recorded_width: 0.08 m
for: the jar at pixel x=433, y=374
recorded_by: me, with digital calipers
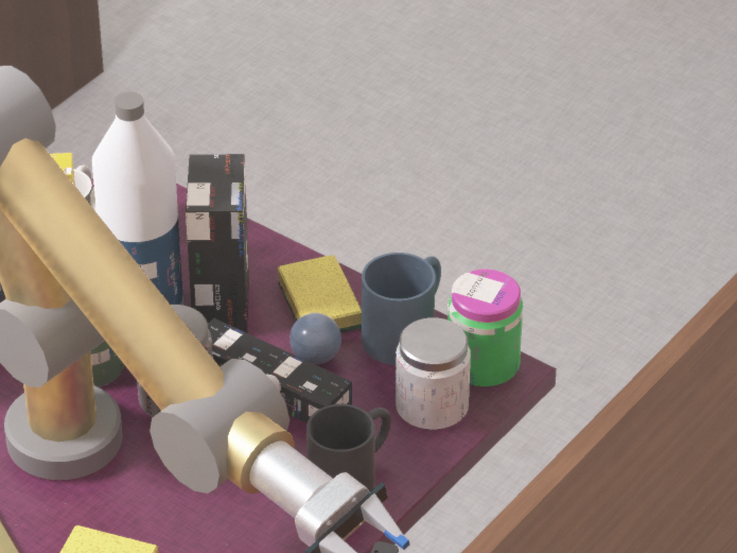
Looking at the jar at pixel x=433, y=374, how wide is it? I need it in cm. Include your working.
Physical size ≈ 8.0 cm, as given
So the width is 8.0 cm.
